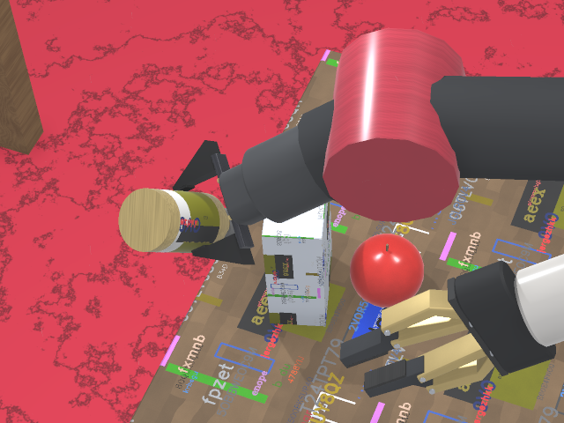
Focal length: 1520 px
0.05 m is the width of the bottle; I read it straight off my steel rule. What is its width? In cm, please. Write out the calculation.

Actual size = 5.0 cm (given)
Answer: 5.0 cm
